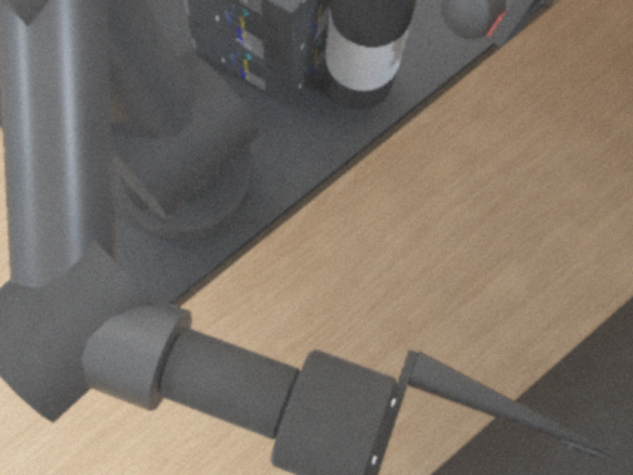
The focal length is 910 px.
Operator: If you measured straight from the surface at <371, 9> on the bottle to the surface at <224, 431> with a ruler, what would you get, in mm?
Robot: 1111 mm.
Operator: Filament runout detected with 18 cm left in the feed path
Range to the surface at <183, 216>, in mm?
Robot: 712 mm.
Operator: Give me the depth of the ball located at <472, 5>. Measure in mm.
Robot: 594 mm.
